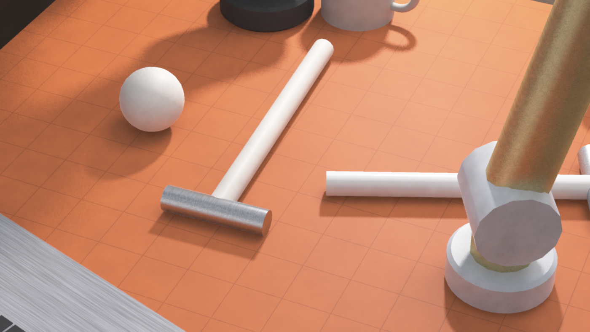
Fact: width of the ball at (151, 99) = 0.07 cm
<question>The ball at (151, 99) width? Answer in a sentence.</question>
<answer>I think there's been a mix-up: it looks like 0.07 m, not 0.07 cm.</answer>
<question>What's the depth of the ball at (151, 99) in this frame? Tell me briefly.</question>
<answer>Close to 1.39 m.</answer>
